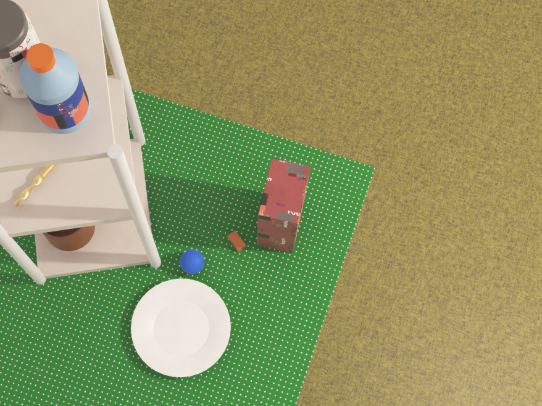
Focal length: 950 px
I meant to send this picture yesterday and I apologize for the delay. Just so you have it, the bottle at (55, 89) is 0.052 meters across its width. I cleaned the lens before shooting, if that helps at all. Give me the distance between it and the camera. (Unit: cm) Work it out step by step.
True size = 5.2 cm, as given
Edge pixels: (29, 100), (79, 75)
Size in pixels = sqrt((79 - 29)^2 + (100 - 75)^2) = 56 px
Depth = focal length * true size / size in pixels = 950 * 5.2 / 56 = 88.2 cm
